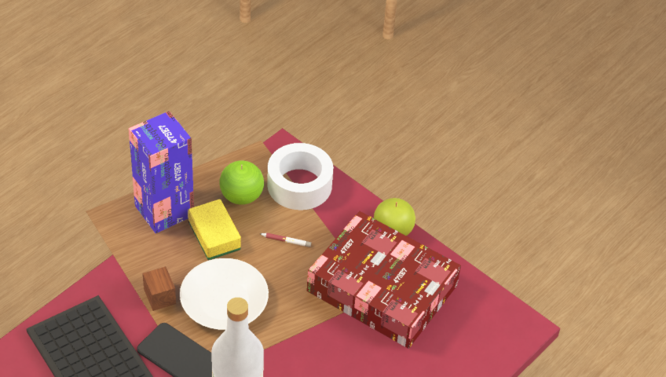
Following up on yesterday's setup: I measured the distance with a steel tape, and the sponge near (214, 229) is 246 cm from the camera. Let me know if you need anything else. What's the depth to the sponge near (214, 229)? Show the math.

Distance ≈ 246.0 cm (given)
There's nothing to calculate: the depth is 246.0 cm.
